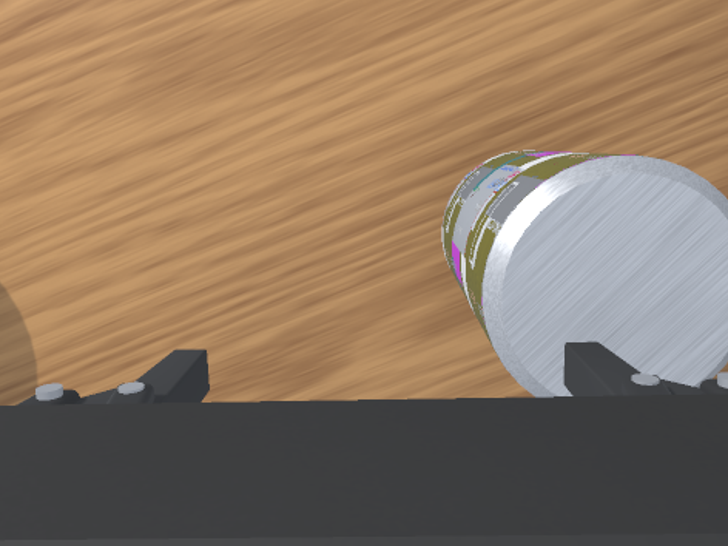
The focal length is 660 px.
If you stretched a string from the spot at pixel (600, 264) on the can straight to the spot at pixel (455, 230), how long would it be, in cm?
7.6

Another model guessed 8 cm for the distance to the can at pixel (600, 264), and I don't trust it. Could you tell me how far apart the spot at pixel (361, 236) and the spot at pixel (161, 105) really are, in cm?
9.9

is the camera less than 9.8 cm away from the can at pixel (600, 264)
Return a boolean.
False

